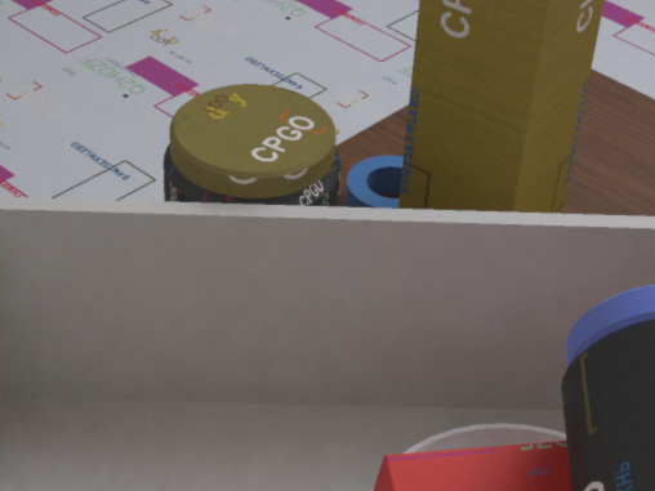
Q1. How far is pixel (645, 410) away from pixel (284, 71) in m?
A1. That's roughly 1.714 m.

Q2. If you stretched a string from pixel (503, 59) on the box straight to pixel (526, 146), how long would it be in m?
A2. It comes to 0.048 m.

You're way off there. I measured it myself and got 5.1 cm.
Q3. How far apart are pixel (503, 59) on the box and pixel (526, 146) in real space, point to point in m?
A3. 0.051 m

